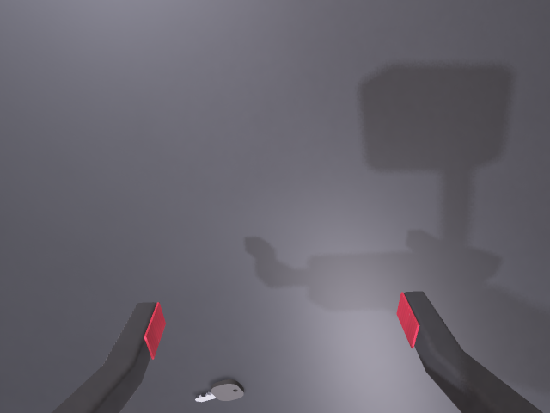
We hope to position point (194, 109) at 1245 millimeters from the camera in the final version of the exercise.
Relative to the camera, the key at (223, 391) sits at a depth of 275 millimeters.
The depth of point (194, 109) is 150 millimeters.
